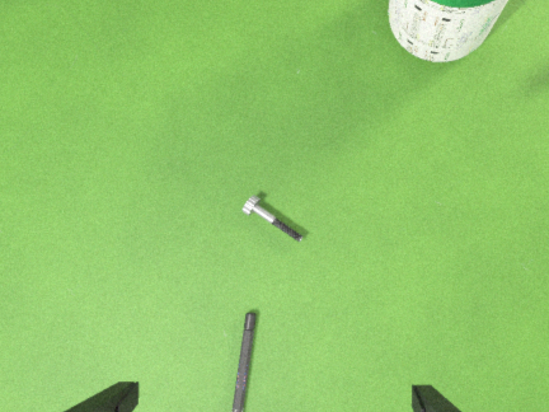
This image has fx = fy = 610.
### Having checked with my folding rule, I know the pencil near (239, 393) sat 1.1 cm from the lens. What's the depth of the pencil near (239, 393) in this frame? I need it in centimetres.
It looks closer to 42.3 cm, so I'd double-check that 1.1 cm.

